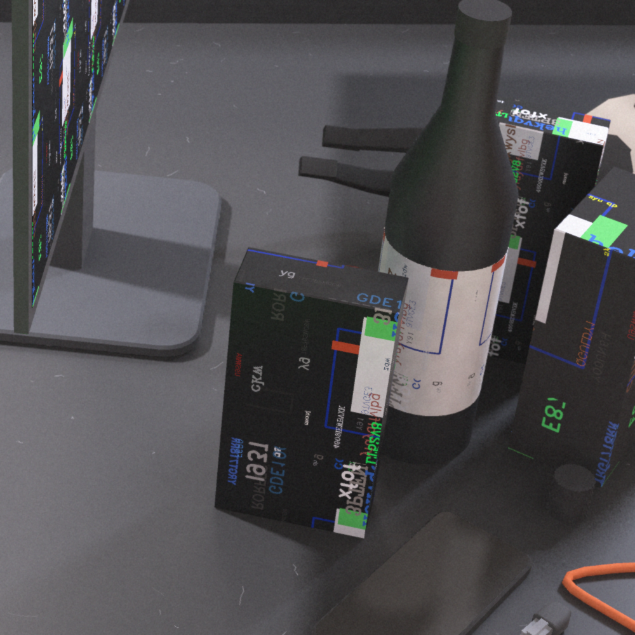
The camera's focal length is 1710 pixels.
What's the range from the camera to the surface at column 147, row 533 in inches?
40 inches.
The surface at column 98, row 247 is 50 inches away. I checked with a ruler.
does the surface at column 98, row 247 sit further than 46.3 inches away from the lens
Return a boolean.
True
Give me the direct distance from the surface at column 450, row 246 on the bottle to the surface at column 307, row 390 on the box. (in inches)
4.8 inches.
